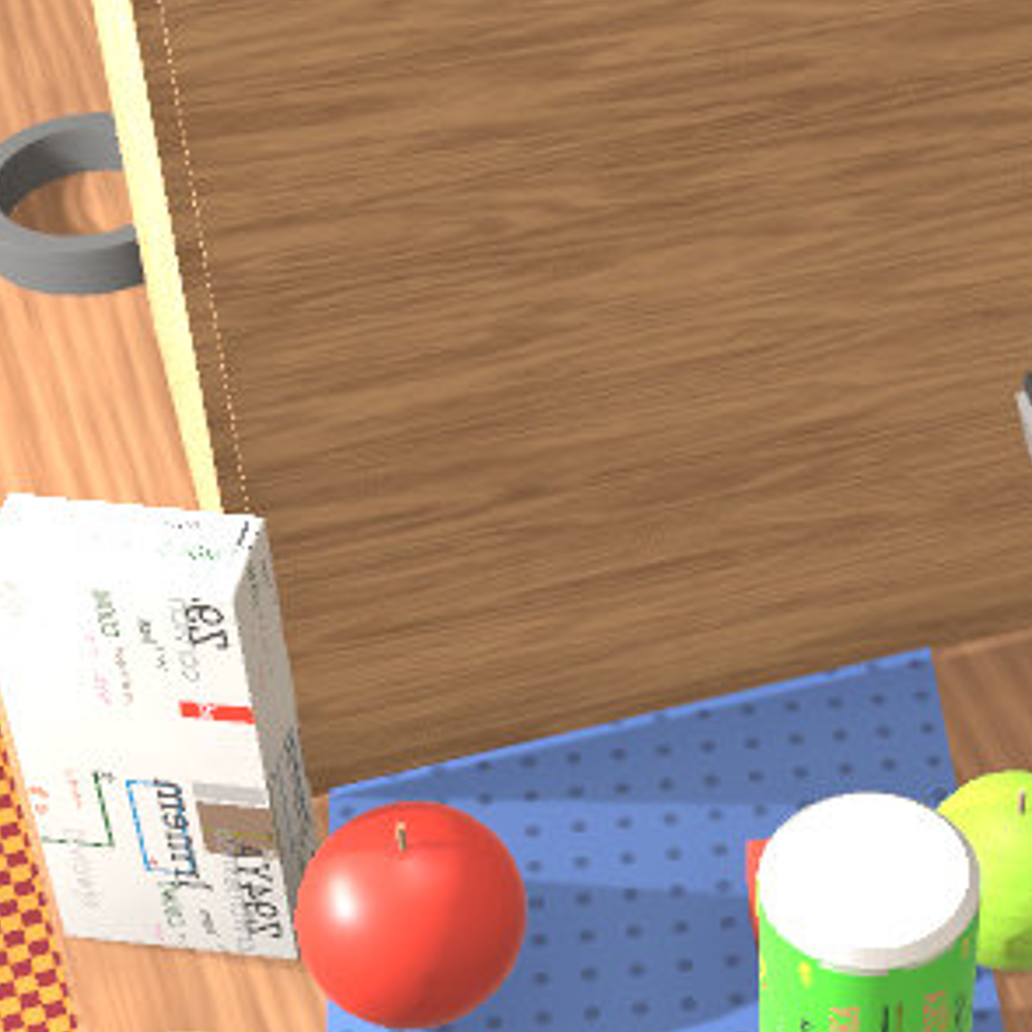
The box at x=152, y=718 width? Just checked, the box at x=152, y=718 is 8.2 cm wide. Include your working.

Real size ~ 8.2 cm (your figure)
So the width is 8.2 cm.
